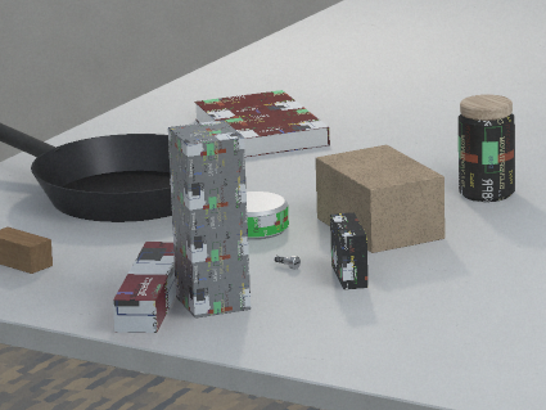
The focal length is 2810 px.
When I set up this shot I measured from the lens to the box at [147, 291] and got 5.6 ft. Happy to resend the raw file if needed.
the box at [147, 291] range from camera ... 5.6 ft
